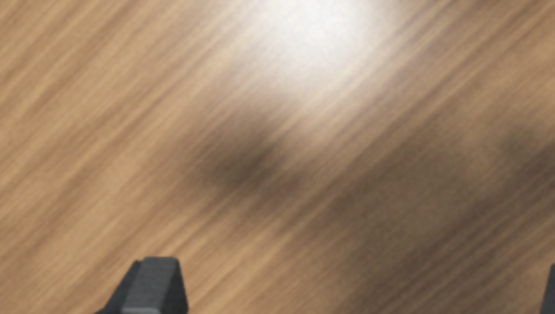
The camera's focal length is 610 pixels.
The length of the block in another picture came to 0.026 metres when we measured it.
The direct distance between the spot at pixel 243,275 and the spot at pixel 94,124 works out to 0.13 metres.
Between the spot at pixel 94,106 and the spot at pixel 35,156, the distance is 0.049 metres.
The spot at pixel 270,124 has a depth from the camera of 0.371 metres.
